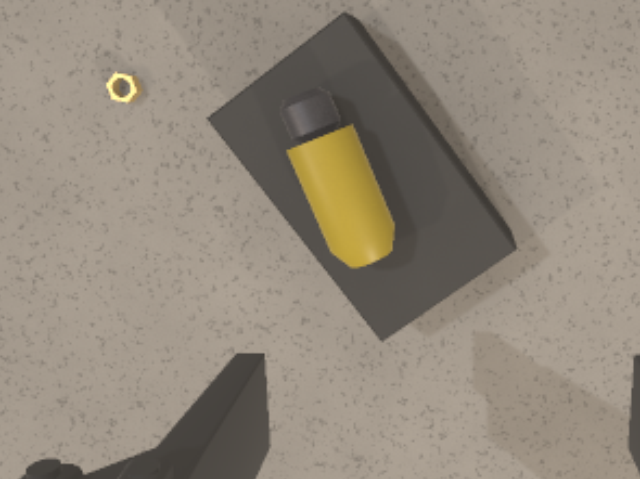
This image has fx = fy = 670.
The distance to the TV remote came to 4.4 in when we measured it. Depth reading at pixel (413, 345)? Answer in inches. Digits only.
10.4

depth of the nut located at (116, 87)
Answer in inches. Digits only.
10.3

